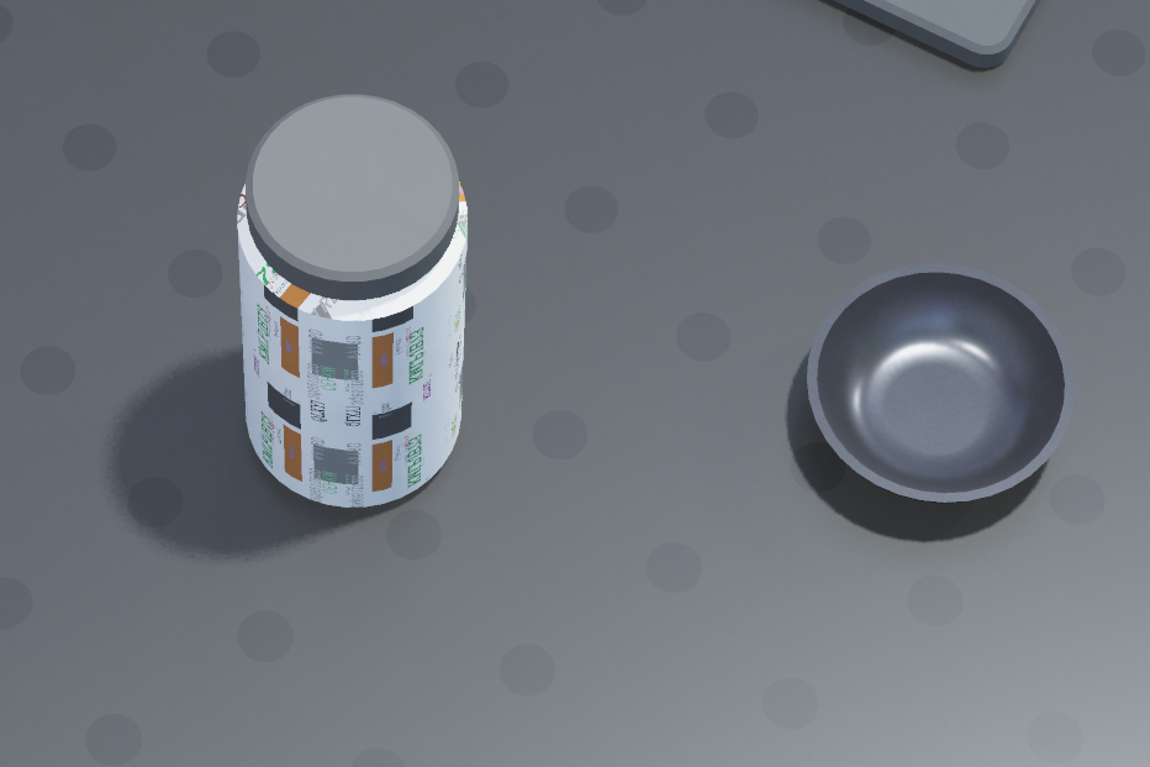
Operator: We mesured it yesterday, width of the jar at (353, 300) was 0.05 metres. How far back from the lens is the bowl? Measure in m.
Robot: 1.33 metres.
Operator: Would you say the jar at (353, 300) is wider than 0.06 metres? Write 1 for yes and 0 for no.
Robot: 0
